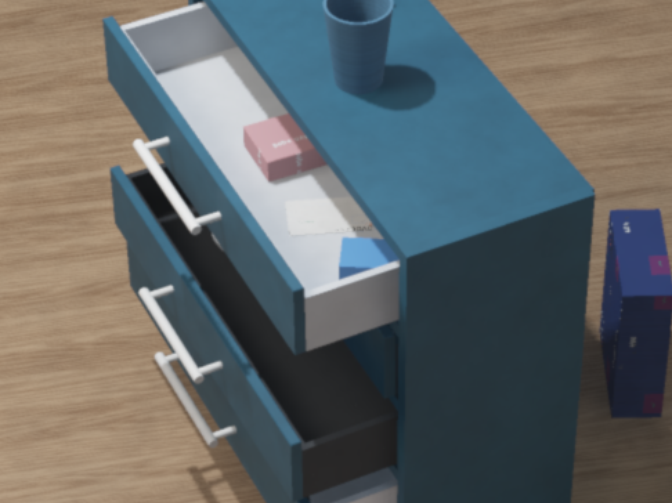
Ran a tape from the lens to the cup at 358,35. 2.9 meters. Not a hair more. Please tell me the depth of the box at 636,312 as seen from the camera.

Depth: 3.3 meters.

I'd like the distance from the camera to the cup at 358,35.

The camera is 2.9 meters from the cup at 358,35.

